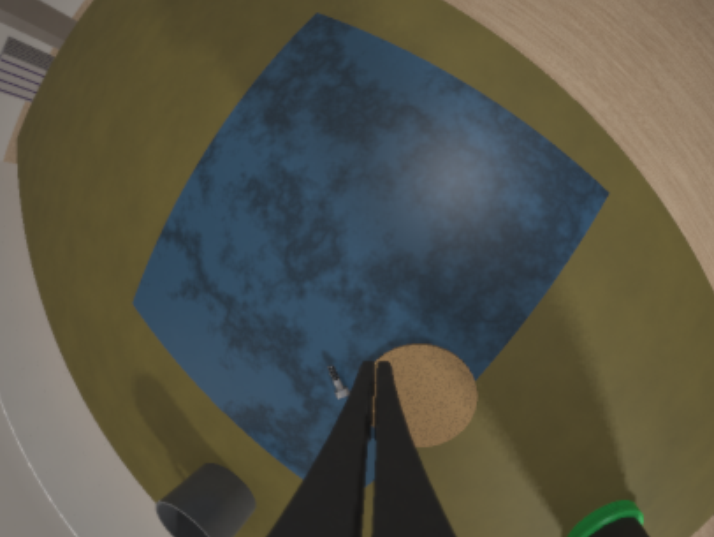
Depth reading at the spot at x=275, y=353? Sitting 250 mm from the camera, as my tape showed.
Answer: 250 mm.
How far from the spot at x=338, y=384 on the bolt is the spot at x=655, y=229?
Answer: 284 mm
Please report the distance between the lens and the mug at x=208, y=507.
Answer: The camera is 216 mm from the mug at x=208, y=507.
